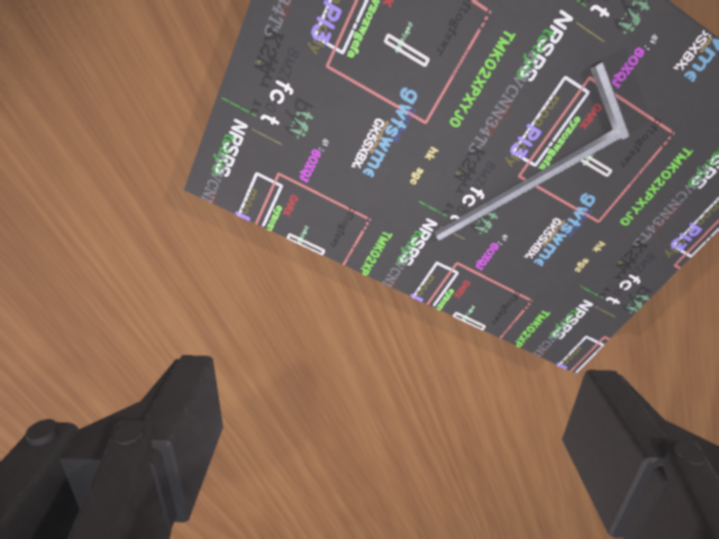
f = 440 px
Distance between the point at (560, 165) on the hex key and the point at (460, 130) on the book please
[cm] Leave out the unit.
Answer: 3.6
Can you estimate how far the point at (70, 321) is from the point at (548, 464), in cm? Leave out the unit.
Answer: 25.4
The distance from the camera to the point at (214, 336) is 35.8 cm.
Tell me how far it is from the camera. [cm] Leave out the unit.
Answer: 35.8
